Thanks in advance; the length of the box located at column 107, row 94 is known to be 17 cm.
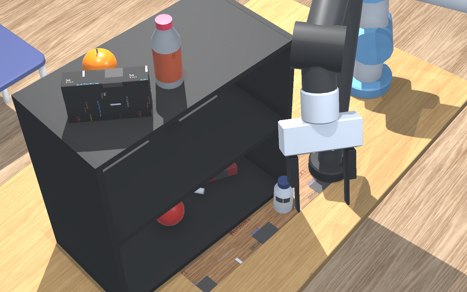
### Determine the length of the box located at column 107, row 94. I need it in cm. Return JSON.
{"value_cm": 17}

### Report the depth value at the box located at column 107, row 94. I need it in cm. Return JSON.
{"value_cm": 148}

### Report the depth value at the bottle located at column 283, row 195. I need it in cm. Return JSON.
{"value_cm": 196}

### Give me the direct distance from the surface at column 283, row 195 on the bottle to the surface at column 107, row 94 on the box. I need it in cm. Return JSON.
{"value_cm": 66}

